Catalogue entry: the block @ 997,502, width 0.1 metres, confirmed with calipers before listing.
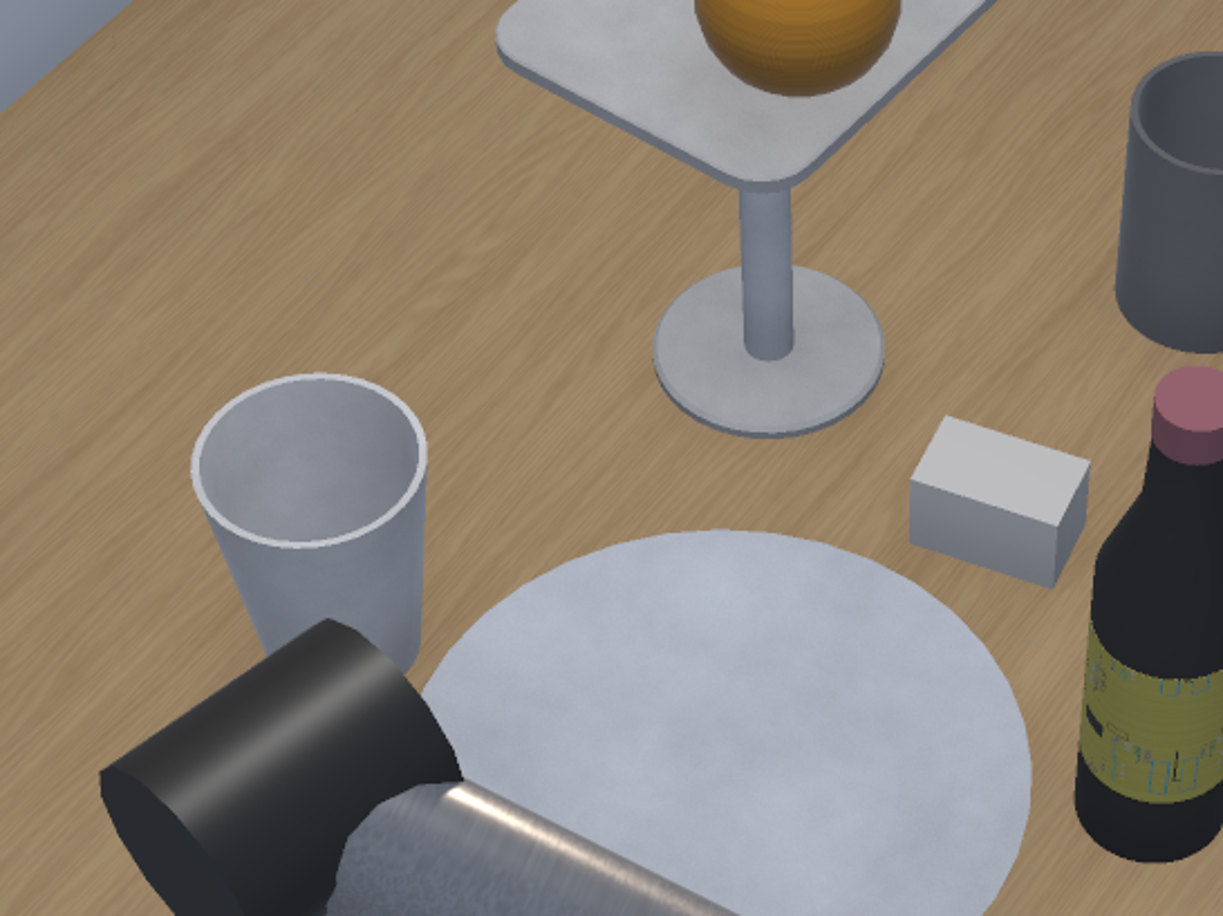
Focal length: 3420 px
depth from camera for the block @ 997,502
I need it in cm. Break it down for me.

Actual size ≈ 10.0 cm (your figure)
Edges: (914, 474), (1083, 529)
Size in the image = √((1083 − 914)² + (529 − 474)²) = 178 px
Depth = focal length × actual size / size in the image = 3420 × 10.0 / 178 = 192.1 cm
